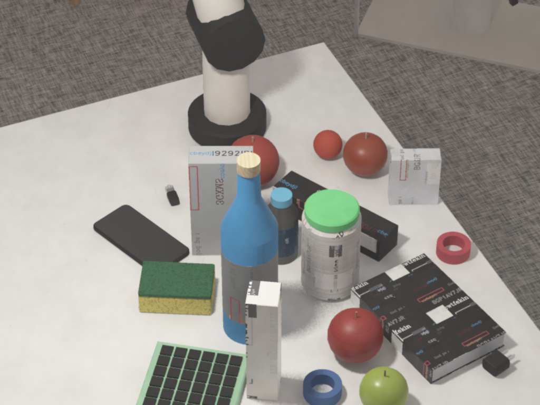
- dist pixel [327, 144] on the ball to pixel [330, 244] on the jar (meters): 0.31
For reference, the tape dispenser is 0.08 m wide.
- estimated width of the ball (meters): 0.04
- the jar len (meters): 0.16
